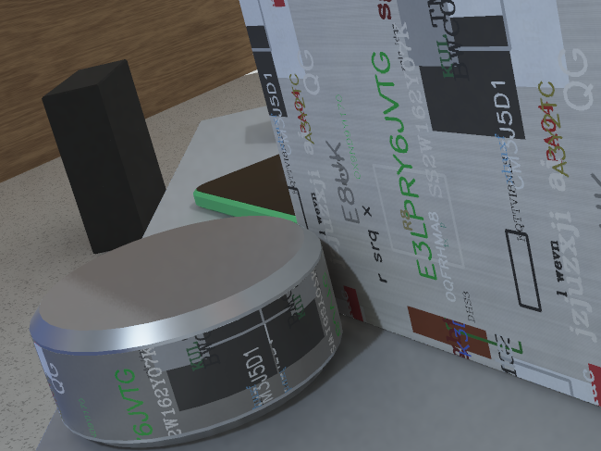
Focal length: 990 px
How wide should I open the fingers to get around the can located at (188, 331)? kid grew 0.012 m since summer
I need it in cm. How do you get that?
Depth ≈ 27.4 cm
Opposite edges: (48, 381), (331, 283)
Size in pixels = √((331 - 48)² + (381 - 283)²) = 299 px
Real size = depth × size in pixels / focal length = 27.4 × 299 / 990 = 8.3 cm
